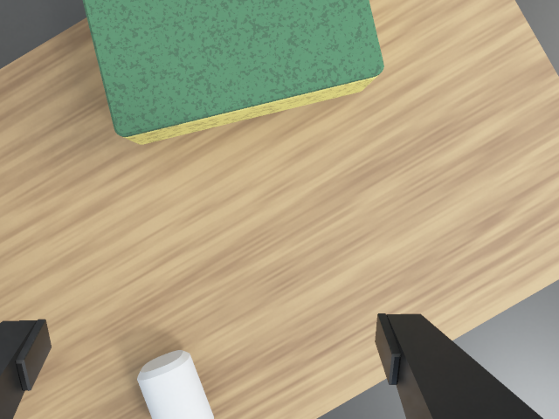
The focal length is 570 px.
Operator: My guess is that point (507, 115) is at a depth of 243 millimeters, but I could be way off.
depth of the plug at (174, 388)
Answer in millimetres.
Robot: approx. 235 millimeters
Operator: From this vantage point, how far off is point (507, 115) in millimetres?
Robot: approx. 265 millimeters
